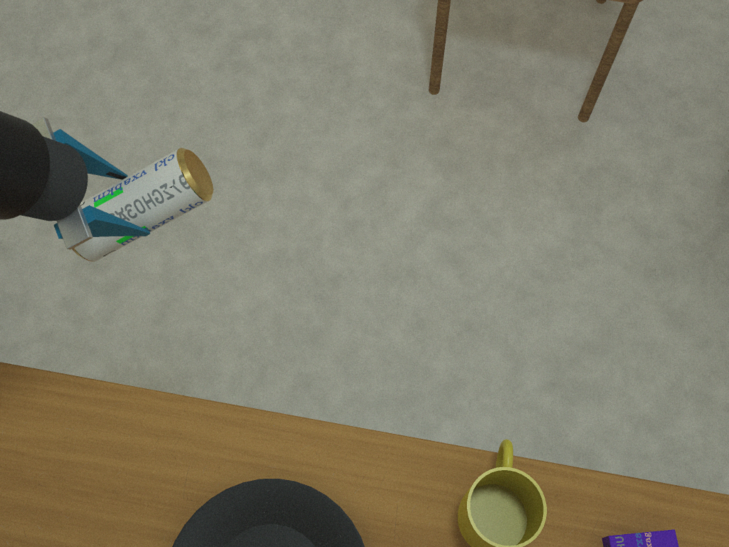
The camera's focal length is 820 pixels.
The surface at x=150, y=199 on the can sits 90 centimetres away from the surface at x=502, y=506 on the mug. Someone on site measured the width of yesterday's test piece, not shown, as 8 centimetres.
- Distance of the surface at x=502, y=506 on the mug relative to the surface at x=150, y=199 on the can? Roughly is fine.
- 90 centimetres
